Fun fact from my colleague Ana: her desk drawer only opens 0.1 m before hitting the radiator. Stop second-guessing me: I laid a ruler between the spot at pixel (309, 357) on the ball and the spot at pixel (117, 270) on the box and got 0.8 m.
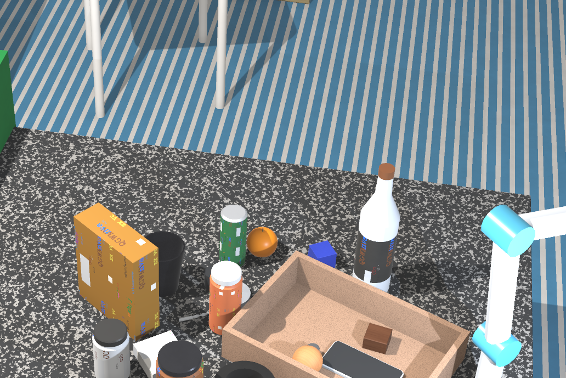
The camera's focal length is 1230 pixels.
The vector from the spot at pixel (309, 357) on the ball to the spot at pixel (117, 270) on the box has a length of 0.8 m.
